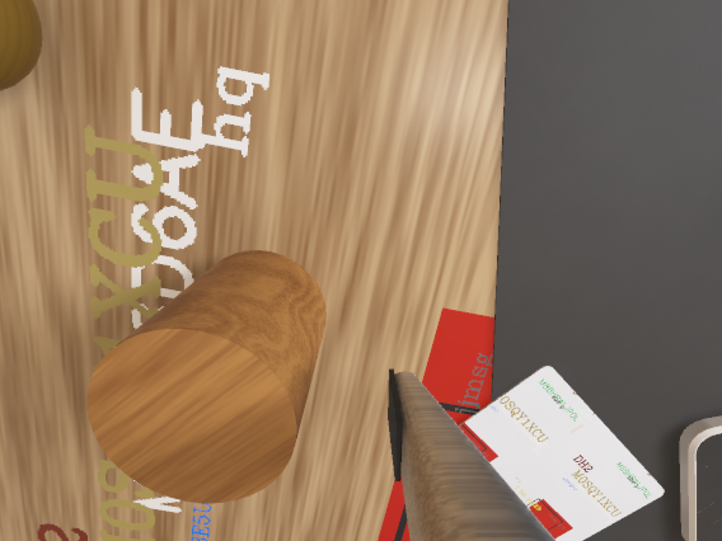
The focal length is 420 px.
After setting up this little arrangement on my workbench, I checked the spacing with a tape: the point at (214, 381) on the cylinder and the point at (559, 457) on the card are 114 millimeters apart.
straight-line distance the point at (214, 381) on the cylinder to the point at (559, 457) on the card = 114 millimeters
